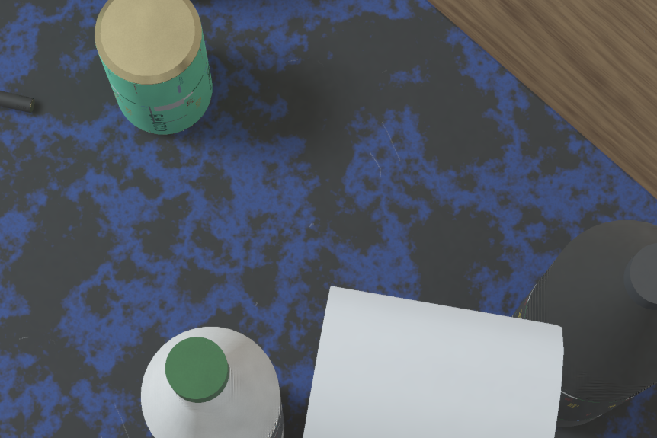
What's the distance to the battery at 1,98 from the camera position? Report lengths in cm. 110.5 cm
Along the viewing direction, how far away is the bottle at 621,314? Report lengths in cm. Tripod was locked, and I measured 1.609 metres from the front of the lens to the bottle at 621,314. 160.9 cm
